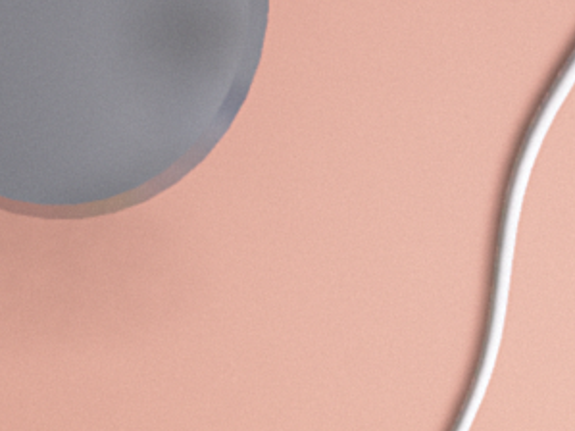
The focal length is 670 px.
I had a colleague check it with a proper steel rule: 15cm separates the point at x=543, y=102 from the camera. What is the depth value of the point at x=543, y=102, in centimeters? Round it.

15cm

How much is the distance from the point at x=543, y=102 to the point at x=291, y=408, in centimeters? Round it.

Roughly 9cm

